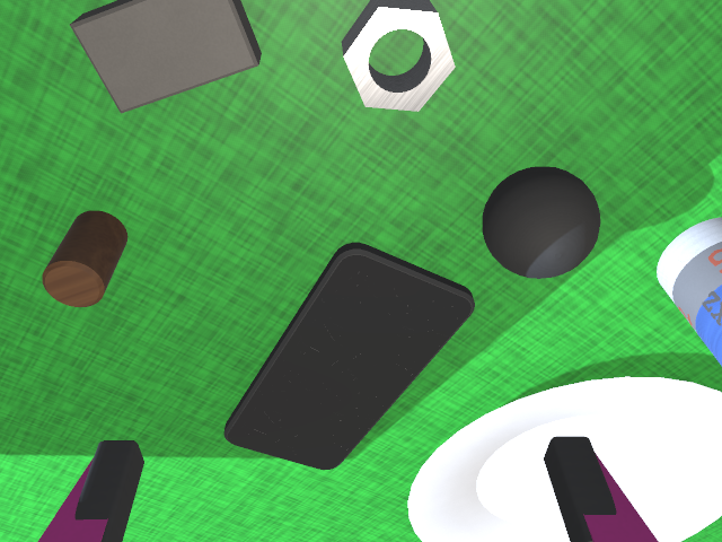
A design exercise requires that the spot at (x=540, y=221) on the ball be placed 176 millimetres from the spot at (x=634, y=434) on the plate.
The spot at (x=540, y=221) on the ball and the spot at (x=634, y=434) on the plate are 198 millimetres apart.
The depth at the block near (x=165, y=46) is 184 millimetres.
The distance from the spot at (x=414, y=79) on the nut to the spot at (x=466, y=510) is 283 millimetres.
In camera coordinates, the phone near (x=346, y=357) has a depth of 285 millimetres.
